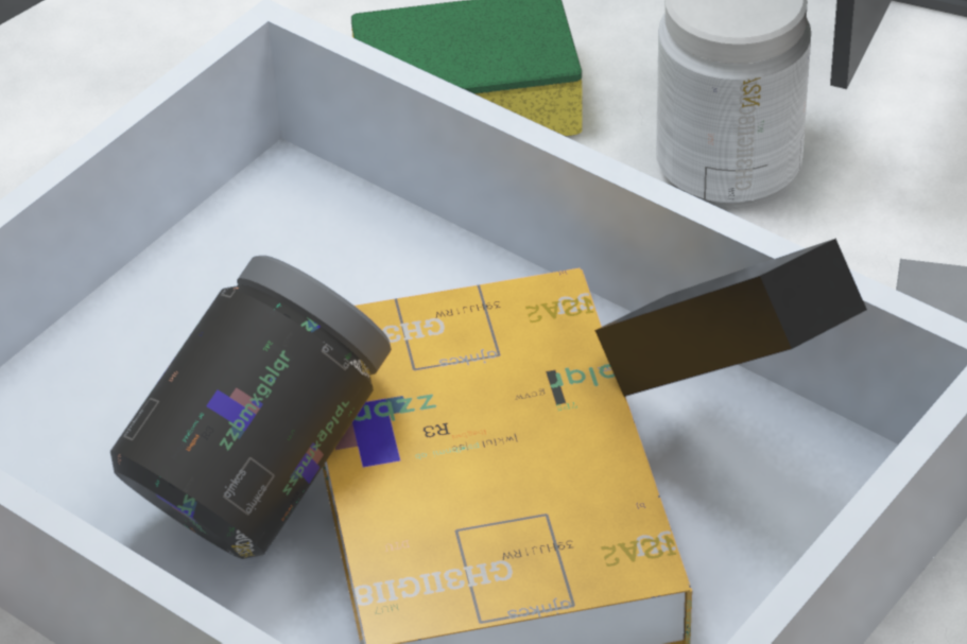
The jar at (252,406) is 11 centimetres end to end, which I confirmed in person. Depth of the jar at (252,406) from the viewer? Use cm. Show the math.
Real span = 11.0 cm (from the question)
Edges: (176, 519), (329, 288)
Span in the image = √((329 - 176)² + (519 - 288)²) = 277 px
Focal length ≈ 2570 px
Depth = focal length × real span / span in the image = 2570 × 11.0 / 277 = 102.1 cm
